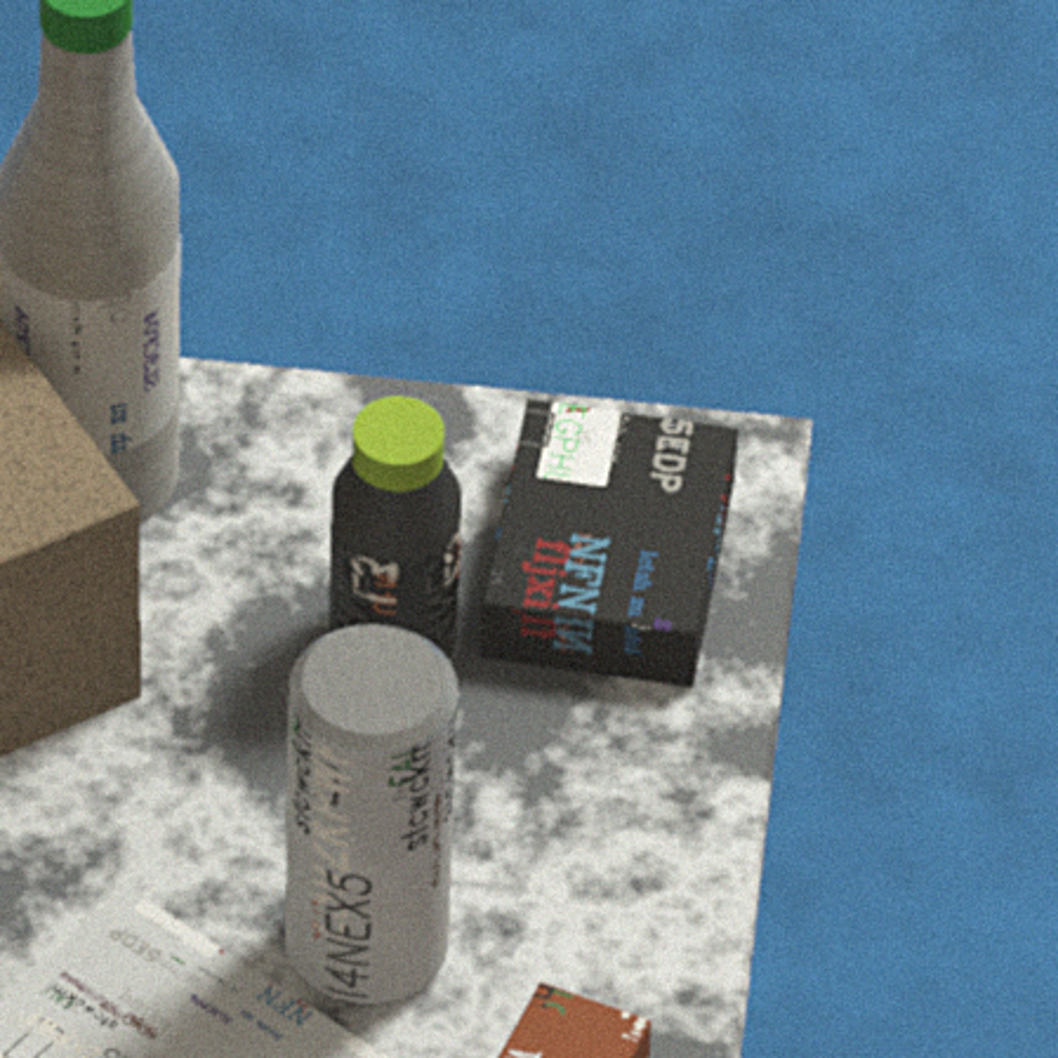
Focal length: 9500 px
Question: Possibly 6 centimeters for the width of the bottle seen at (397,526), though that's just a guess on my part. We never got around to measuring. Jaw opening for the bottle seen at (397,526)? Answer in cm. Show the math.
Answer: Depth ≈ 310.7 cm
Endpoints: (330, 524), (460, 529)
Span in pixels = √((460 - 330)² + (529 - 524)²) = 130 px
Actual span = depth · span in pixels / focal length = 310.7 · 130 / 9500 = 4.3 cm
